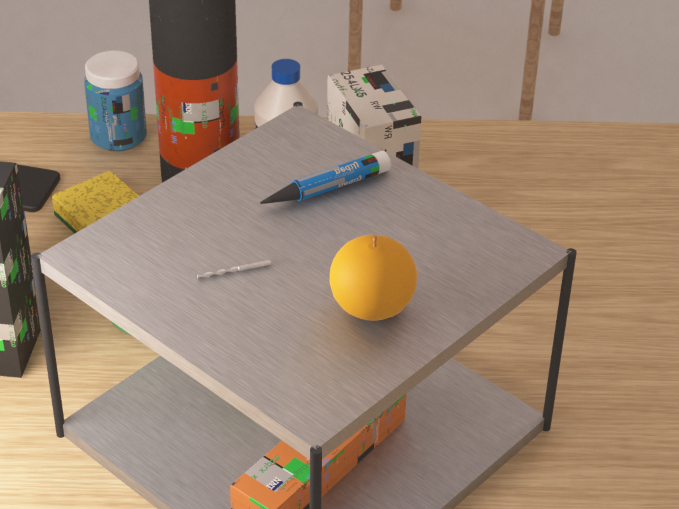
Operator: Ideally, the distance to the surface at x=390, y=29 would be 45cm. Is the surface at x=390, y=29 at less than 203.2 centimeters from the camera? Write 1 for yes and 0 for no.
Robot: 0
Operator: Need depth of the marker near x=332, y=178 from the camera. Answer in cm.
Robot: ~133.3 centimeters.
